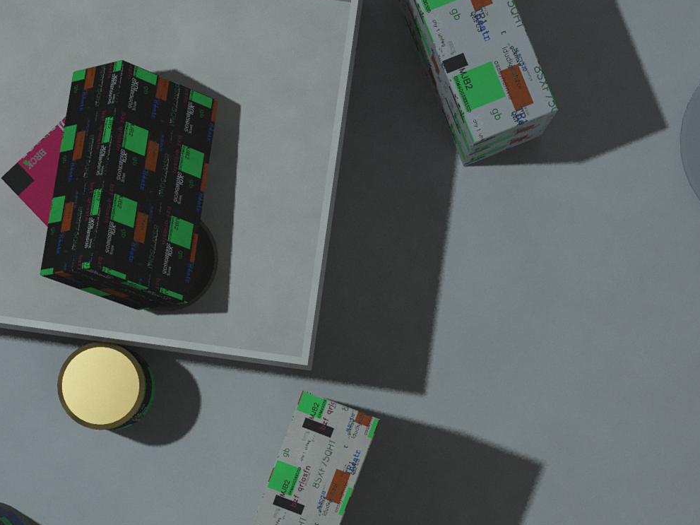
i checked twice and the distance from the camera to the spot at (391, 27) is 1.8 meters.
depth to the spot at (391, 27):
1.8 meters
